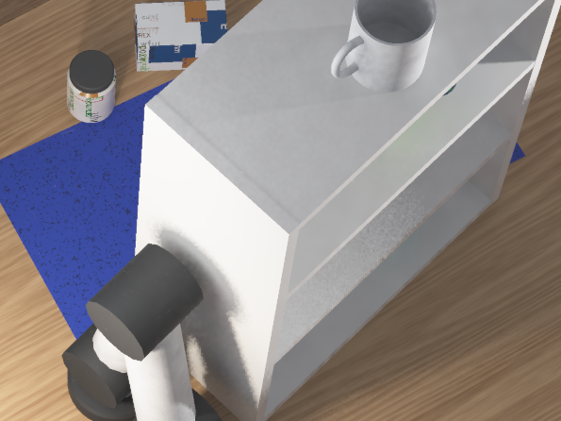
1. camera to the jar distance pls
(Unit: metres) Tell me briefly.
The distance from the camera to the jar is 4.02 m.
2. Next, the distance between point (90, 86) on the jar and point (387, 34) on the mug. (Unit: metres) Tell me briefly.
Point (90, 86) on the jar and point (387, 34) on the mug are 0.66 m apart.
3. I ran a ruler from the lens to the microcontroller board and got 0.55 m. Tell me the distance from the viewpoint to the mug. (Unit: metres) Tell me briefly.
Along the camera's viewing axis, the mug is 3.46 m out.
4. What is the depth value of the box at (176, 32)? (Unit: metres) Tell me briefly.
The camera sees the box at (176, 32) at a depth of 4.09 m.
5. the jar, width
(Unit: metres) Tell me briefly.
Width-wise, the jar comes in at 0.06 m.
